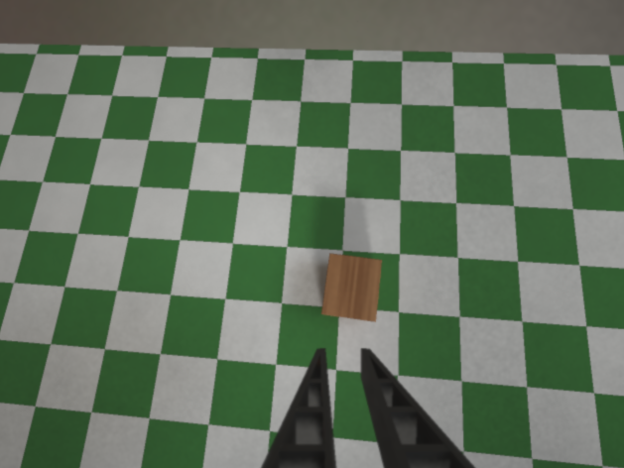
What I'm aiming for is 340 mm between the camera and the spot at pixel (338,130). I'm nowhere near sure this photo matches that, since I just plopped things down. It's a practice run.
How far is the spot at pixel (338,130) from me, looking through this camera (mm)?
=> 267
